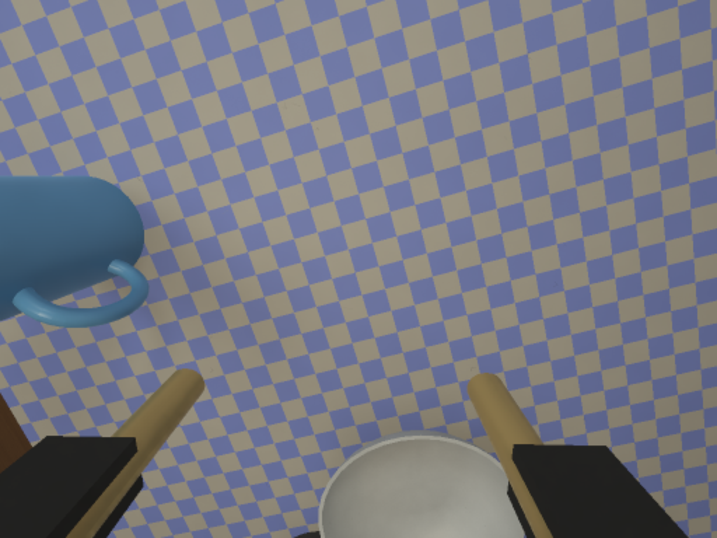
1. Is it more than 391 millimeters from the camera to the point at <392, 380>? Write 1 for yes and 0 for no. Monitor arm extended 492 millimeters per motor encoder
0
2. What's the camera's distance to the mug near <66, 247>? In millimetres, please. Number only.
193
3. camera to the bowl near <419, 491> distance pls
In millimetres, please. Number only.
303
